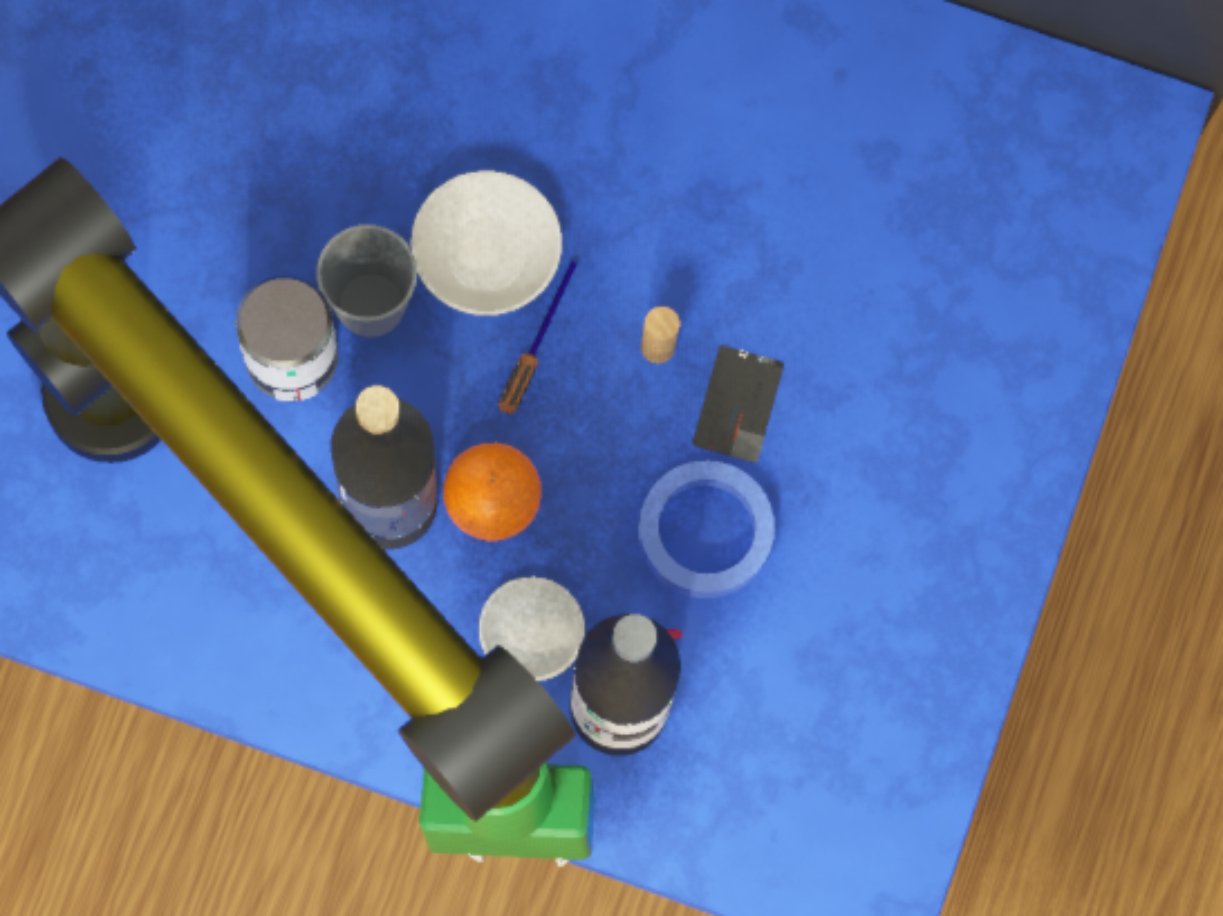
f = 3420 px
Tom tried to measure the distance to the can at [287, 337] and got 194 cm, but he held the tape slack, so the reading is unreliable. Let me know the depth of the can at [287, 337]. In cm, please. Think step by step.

Physical size ≈ 7.0 cm
Opposite edges: (242, 347), (332, 329)
Size in the image = sqrt((332 - 242)^2 + (347 - 329)^2) = 92 px
Depth = focal length * physical size / size in the image = 3420 * 7.0 / 92 = 260.2 cm
